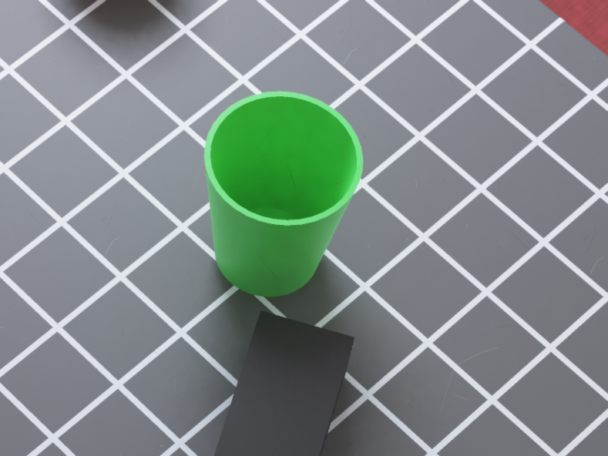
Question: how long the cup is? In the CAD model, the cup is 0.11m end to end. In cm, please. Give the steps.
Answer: True size = 11.0 cm (your figure)
There's nothing to calculate: the length is 11.0 cm.
